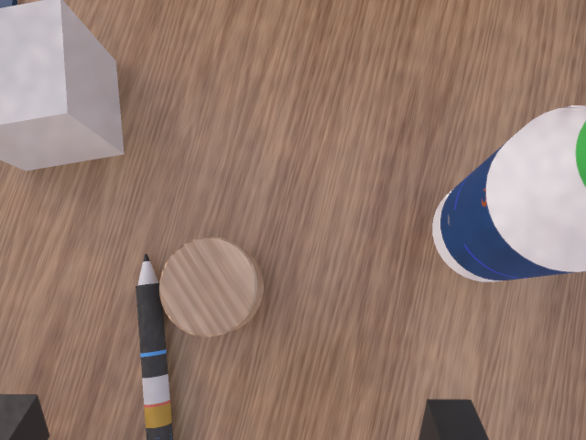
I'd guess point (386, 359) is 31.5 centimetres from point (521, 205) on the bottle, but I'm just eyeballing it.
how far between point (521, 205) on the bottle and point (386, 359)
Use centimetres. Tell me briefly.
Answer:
I get 10.3 cm.
